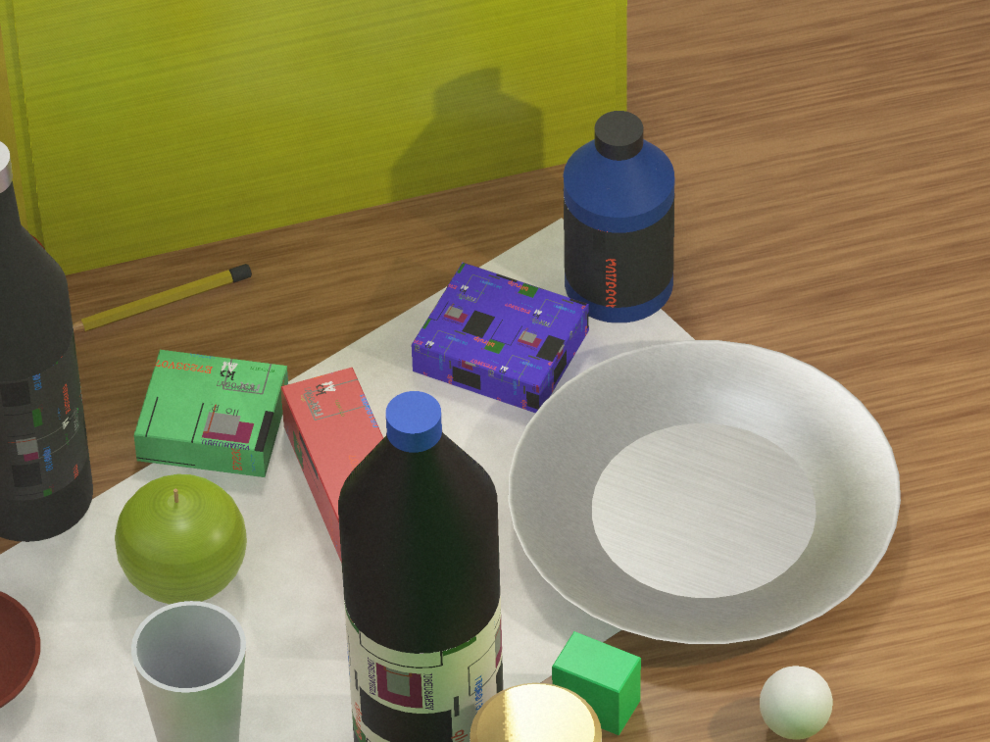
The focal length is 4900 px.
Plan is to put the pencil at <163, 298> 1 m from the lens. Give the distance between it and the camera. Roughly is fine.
3.1 m or so.
